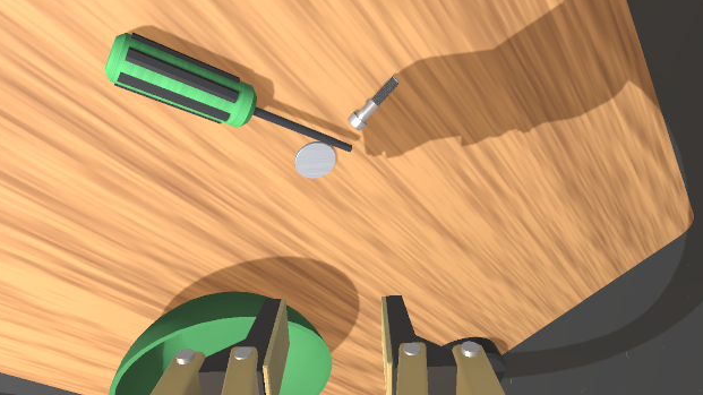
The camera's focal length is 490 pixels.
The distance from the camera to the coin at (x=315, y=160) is 26.7 cm.
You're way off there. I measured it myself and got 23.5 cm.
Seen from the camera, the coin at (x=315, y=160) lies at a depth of 23.5 cm.
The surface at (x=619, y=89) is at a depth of 26.5 cm.
